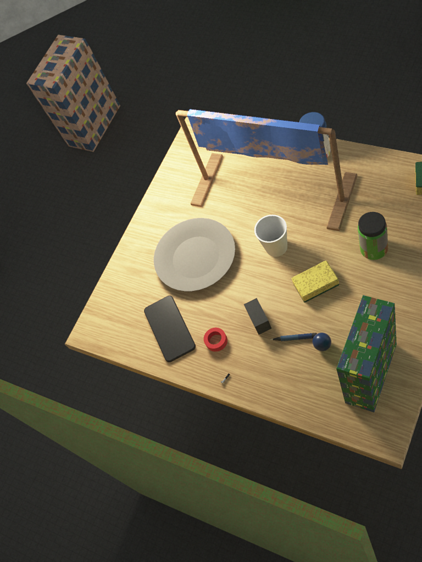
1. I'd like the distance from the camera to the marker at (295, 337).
That's 151 cm.
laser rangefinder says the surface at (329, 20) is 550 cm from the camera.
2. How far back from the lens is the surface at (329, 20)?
That's 550 cm.
